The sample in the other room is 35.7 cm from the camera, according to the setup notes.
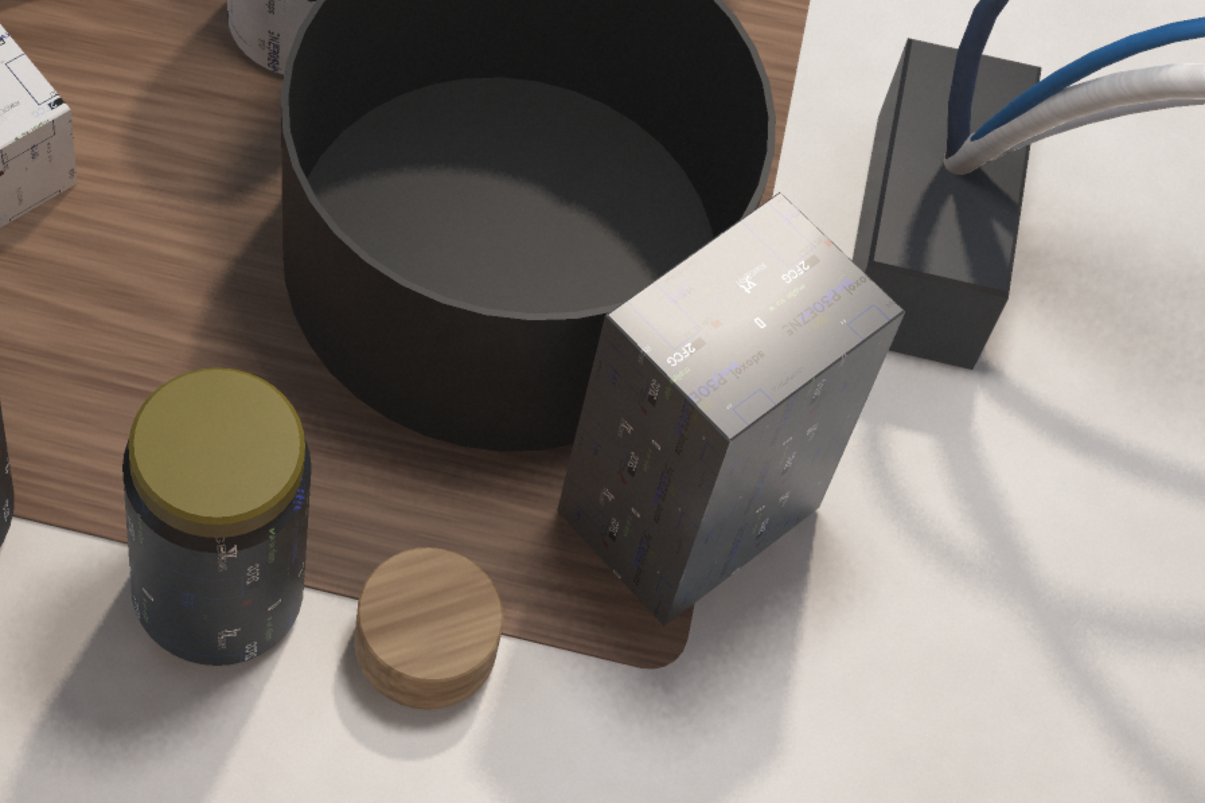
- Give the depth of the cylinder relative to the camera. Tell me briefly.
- 104 cm, roughly.
